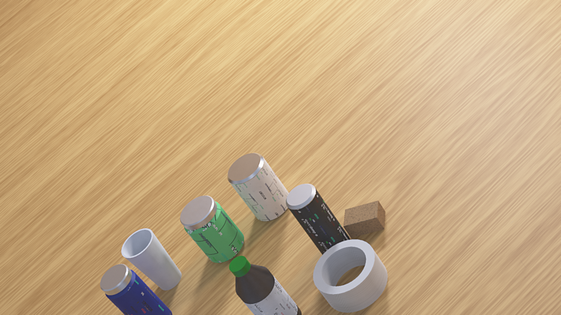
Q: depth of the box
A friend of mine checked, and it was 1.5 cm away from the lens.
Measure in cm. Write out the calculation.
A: 1.5 cm can't be right, so I'll go by the picture.
Actual span ~ 4.7 cm
Endpoints: (360, 205), (367, 233)
Apparent span = sqrt((367 - 360)**2 + (233 - 205)**2) = 29 px
Focal length ~ 900 px
Depth = focal length * actual span / apparent span = 900 * 4.7 / 29 = 145.9 cm
